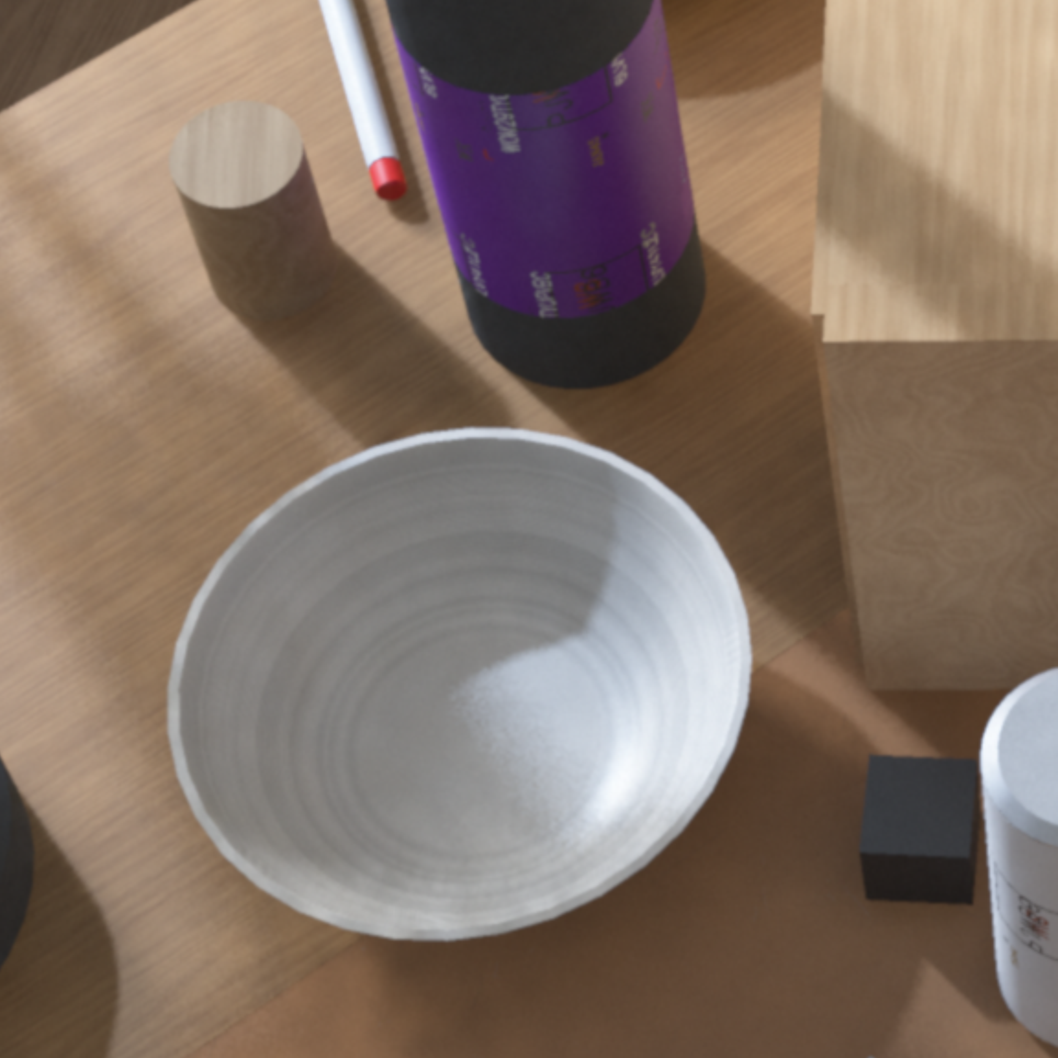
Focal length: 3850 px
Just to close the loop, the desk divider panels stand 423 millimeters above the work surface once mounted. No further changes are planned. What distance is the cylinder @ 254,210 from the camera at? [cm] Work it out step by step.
True size: about 7.1 cm
Edges: (219, 106), (289, 315)
Size in pixels = sqrt((289 - 219)^2 + (315 - 106)^2) = 220 px
Depth = focal length * true size / size in pixels = 3850 * 7.1 / 220 = 124.2 cm
